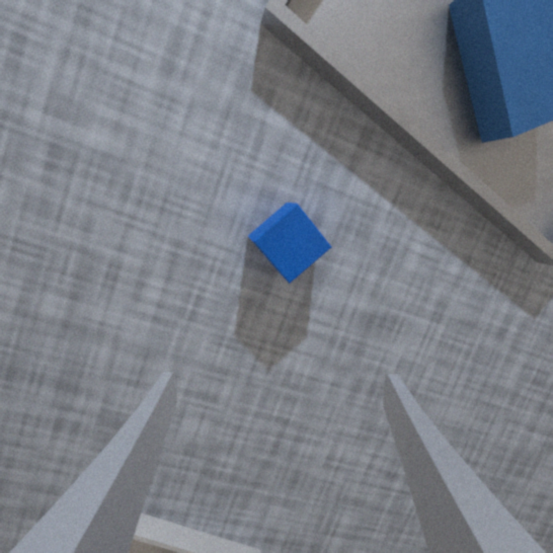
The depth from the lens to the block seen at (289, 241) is 22cm.
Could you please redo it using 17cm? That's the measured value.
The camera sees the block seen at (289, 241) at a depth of 17cm.
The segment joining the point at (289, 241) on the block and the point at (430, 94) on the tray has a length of 10cm.
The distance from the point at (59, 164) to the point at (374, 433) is 21cm.
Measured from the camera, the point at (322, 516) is 23cm away.
